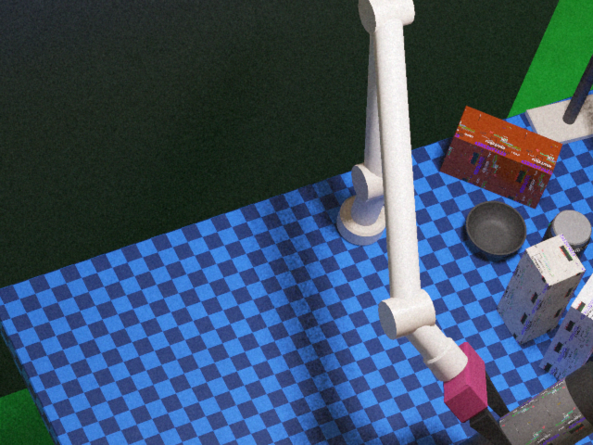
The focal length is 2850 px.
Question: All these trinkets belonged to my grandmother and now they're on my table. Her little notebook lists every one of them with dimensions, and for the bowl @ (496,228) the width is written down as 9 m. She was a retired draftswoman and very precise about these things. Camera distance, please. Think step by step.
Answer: 9 m can't be right, so I'll go by the picture.
Physical size ≈ 9.2 cm
Opposite edges: (466, 228), (525, 228)
Size in pixels = 525 - 466 = 59 px
Distance = focal length * physical size / size in pixels = 2850 * 9.2 / 59 = 444.4 cm
